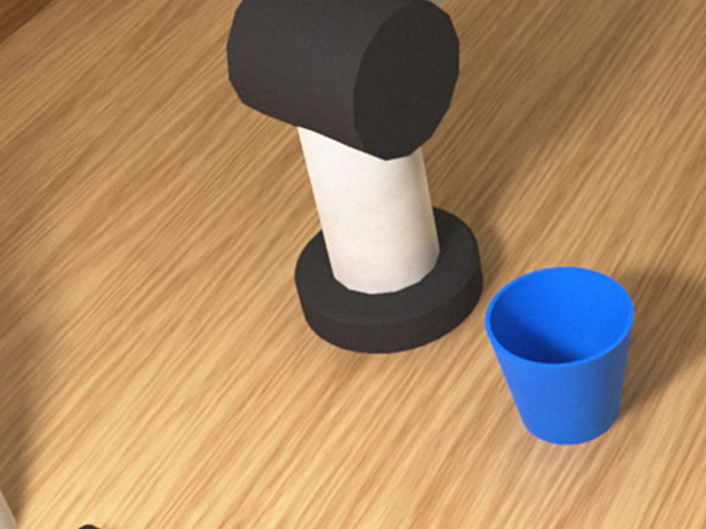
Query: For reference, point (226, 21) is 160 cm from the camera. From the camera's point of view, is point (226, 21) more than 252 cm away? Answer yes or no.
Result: no
